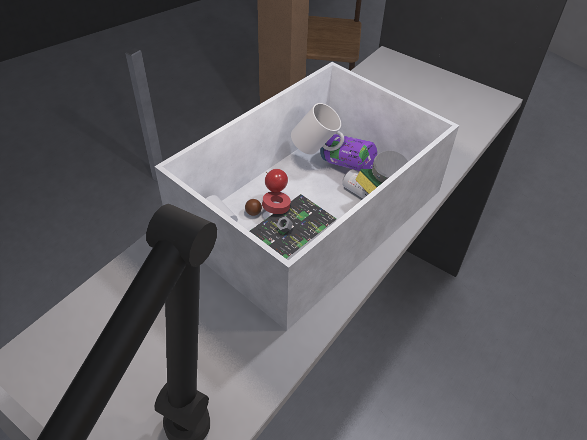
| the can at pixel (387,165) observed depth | 52.5 inches |
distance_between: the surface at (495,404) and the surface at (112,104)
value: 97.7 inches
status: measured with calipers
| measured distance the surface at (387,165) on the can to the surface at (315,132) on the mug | 7.6 inches |
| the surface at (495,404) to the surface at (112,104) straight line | 97.7 inches |
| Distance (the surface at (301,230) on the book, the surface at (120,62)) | 103 inches |
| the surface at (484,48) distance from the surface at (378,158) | 26.7 inches |
